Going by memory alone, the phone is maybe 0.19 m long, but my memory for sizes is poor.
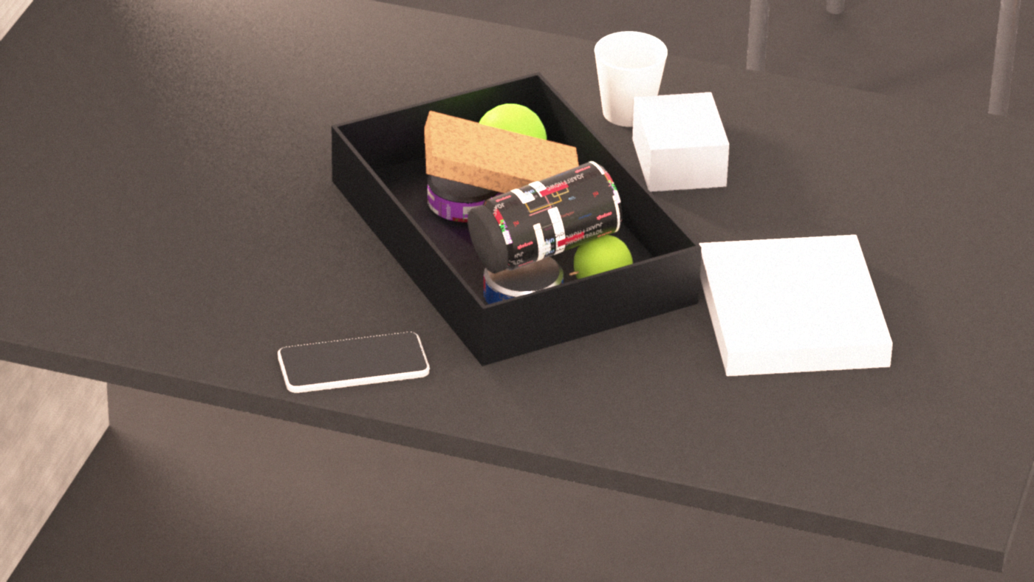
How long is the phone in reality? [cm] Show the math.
Depth ≈ 383.1 cm
Edge pixels: (282, 371), (424, 353)
Apparent span = √((424 - 282)² + (371 - 353)²) = 143 px
Focal length ≈ 3660 px
True span = depth · apparent span / focal length = 383.1 · 143 / 3660 = 15.0 cm
